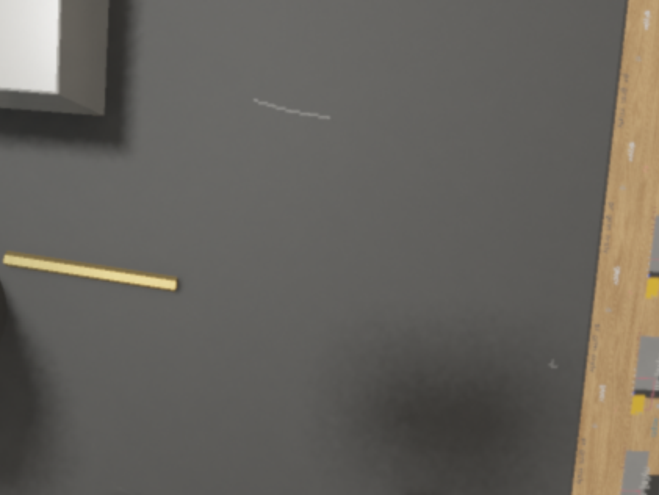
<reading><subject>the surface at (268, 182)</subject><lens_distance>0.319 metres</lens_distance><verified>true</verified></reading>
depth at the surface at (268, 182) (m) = 0.319
